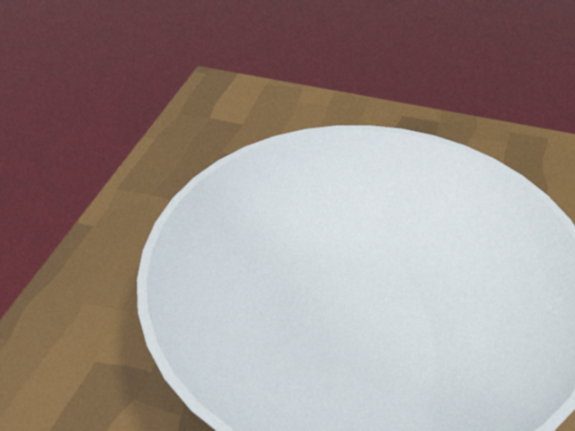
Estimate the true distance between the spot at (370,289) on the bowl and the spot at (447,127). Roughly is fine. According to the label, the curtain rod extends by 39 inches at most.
Roughly 5 inches.
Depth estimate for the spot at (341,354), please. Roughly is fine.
Roughly 10 inches.
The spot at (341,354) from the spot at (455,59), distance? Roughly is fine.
Roughly 69 inches.
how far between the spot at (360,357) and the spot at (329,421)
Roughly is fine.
Roughly 1 inch.
